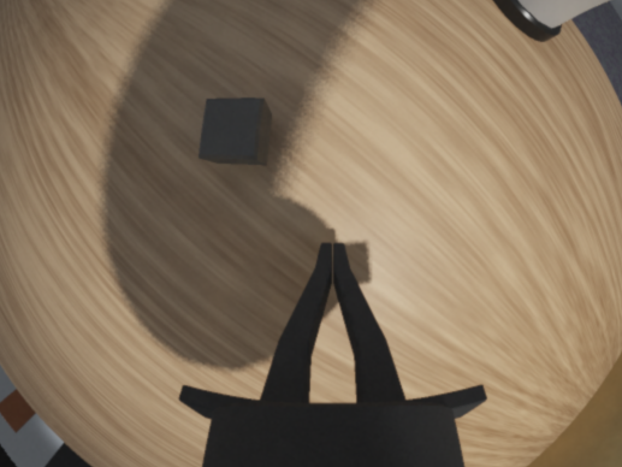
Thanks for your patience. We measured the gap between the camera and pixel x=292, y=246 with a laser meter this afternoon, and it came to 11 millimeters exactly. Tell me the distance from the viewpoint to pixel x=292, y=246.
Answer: Roughly 139 millimeters. The 11 millimeters figure must have the wrong number or unit.
